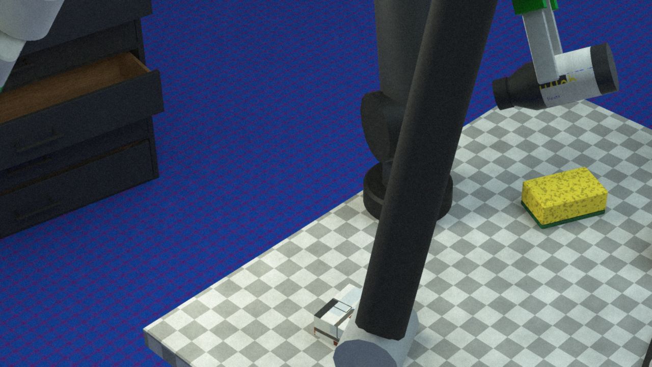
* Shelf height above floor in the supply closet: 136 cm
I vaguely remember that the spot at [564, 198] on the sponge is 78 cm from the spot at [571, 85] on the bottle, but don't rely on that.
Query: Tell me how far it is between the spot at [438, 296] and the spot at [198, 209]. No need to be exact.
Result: around 159 cm
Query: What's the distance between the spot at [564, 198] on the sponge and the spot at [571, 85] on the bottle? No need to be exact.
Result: around 43 cm
